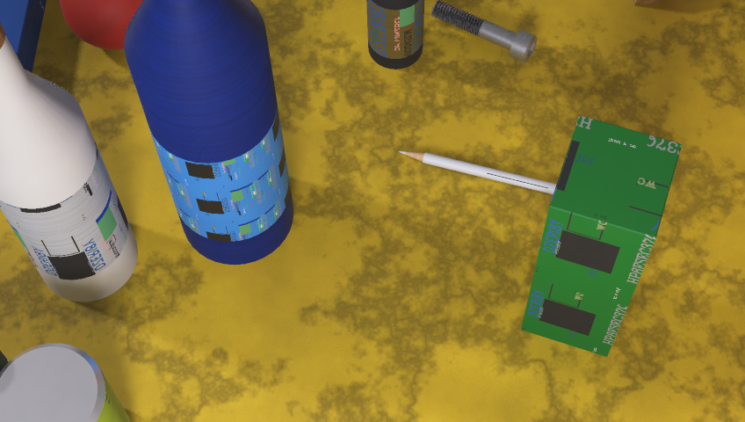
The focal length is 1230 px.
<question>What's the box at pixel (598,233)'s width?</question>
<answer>Approximately 6.5 centimeters.</answer>
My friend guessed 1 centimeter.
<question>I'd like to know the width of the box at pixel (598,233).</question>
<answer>Approximately 6.5 centimeters.</answer>
